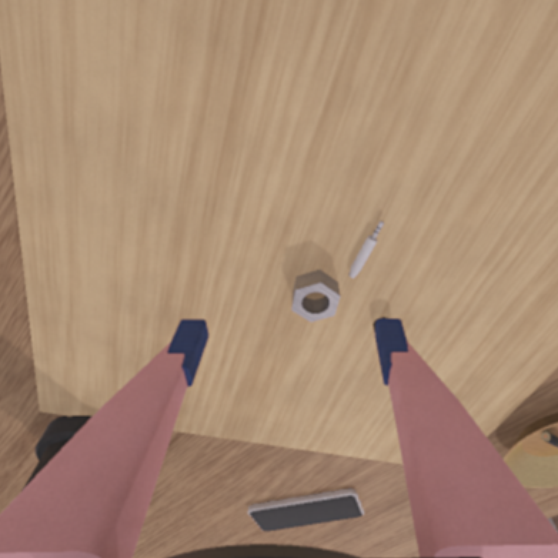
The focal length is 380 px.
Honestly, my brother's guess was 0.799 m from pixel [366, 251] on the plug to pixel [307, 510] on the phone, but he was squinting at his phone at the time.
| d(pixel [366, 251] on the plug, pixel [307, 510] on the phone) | 0.39 m |
